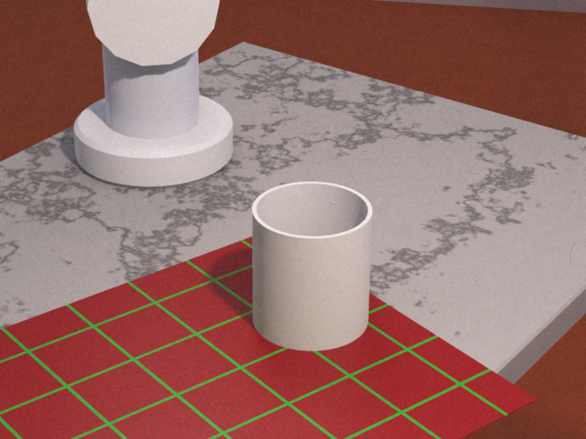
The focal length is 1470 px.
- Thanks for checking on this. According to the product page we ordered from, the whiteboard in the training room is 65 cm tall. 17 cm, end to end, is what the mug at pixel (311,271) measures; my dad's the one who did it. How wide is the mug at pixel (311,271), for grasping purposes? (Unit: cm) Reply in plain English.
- 11.4 cm wide.
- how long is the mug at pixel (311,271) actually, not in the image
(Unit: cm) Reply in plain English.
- That's given as 17 cm.
